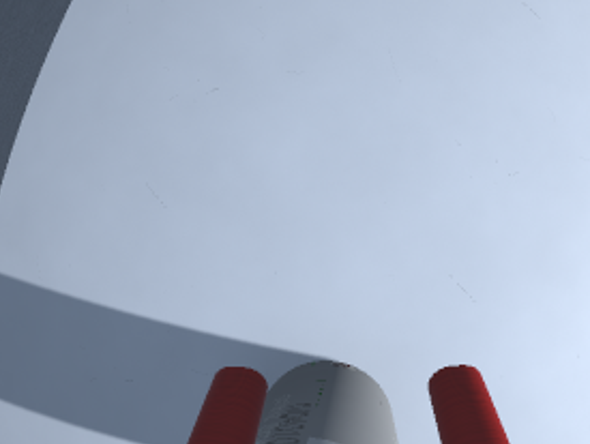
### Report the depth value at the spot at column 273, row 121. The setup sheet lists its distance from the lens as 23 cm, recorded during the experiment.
23 cm

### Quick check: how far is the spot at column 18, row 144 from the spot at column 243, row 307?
16.8 cm

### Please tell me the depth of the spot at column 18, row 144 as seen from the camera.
25.1 cm

